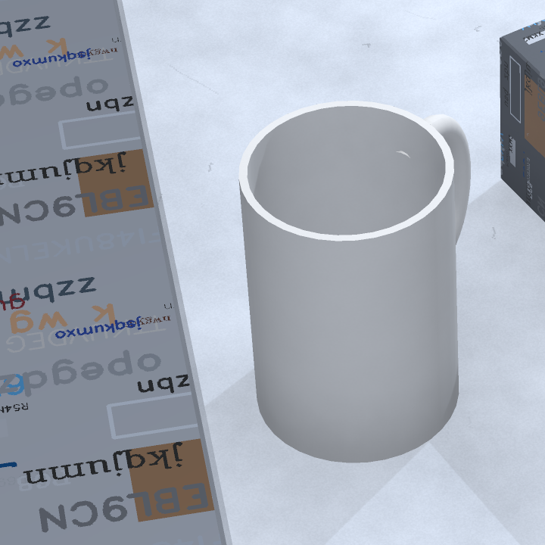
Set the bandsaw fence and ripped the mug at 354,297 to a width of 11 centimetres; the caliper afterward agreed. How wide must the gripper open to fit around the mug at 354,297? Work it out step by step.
True span = 11.0 cm, as given
So the width is 11.0 cm.
